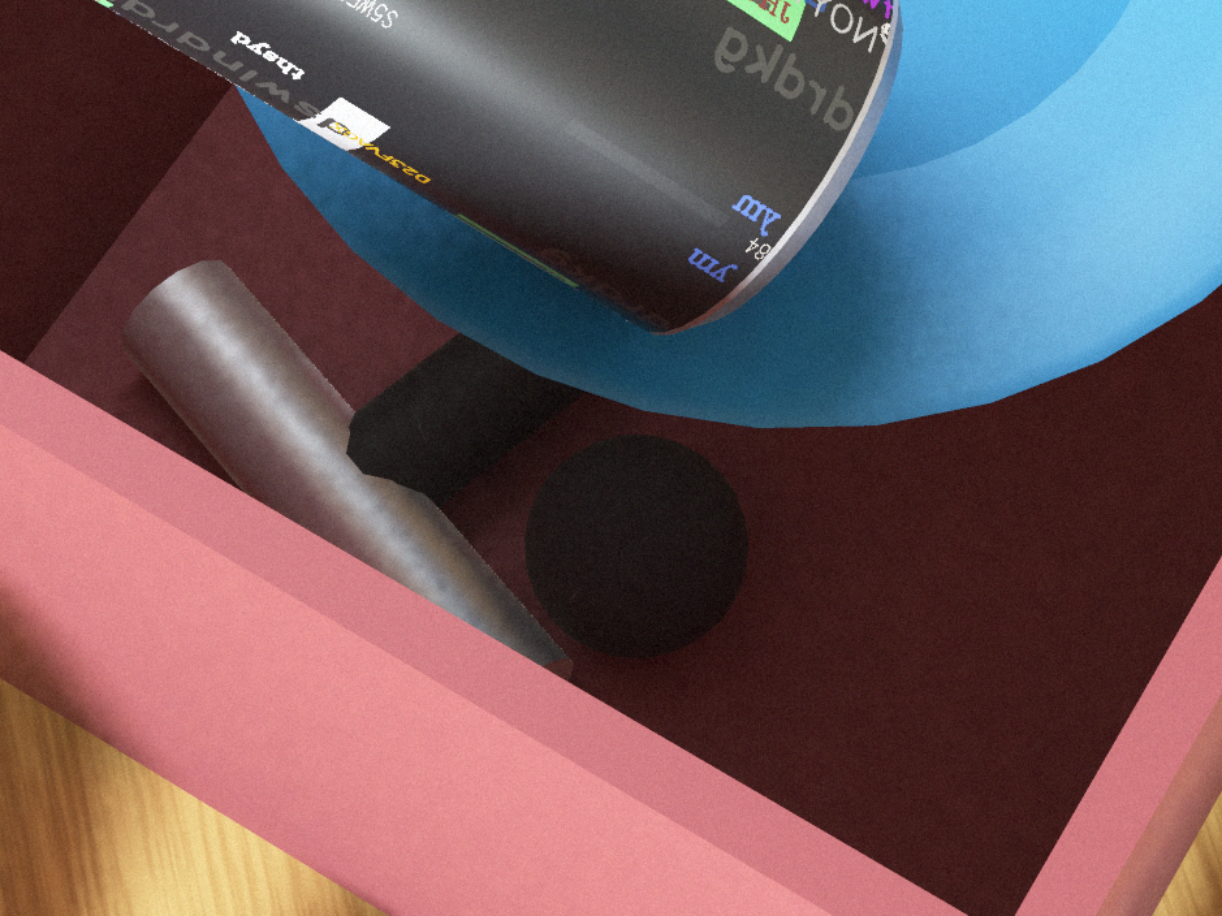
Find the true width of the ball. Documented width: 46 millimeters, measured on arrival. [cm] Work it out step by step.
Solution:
Actual size = 4.6 cm (from the question)
Answer: 4.6 cm
